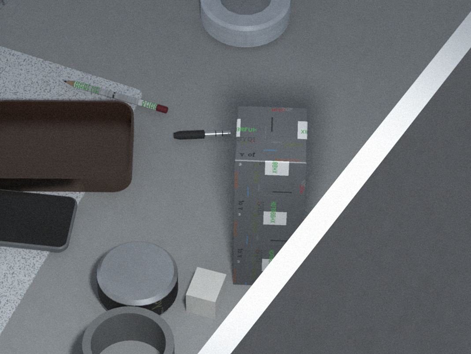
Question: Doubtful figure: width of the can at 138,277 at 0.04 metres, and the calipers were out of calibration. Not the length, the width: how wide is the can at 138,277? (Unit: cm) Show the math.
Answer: Distance from the camera: about 212.7 cm
Edge pixels: (97, 273), (177, 280)
Apparent span = sqrt((177 - 97)^2 + (280 - 273)^2) = 80 px
Focal length: about 2040 px
Physical span = distance from the camera * apparent span / focal length = 212.7 * 80 / 2040 = 8.3 cm
